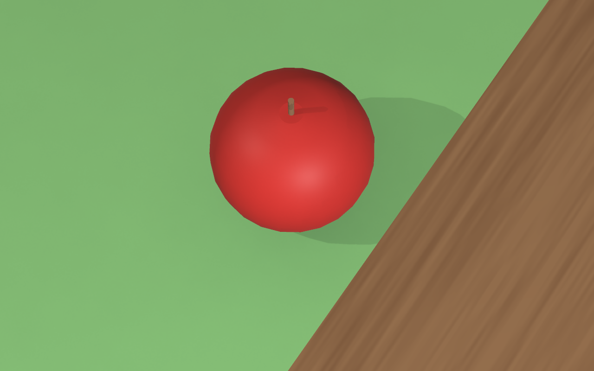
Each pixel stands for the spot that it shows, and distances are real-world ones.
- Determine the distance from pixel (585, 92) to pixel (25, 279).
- 36 centimetres
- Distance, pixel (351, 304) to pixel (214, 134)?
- 31.2 centimetres
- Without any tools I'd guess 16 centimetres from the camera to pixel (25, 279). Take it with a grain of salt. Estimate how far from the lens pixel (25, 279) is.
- 71.6 centimetres
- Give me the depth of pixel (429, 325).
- 38.8 centimetres
